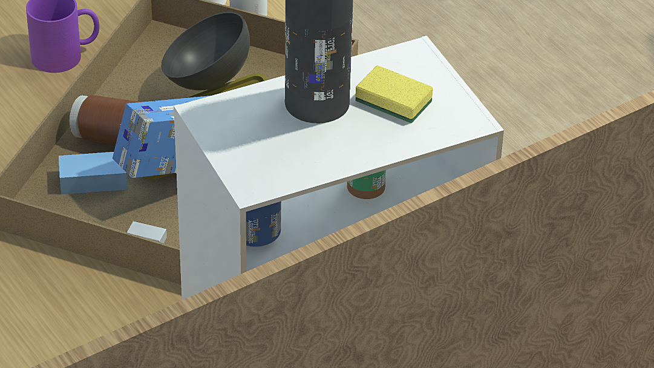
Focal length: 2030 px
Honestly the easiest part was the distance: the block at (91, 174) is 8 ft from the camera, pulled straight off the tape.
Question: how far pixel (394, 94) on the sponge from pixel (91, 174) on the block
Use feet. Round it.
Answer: 2 ft.

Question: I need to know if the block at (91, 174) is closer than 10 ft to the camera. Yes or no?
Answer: Yes.

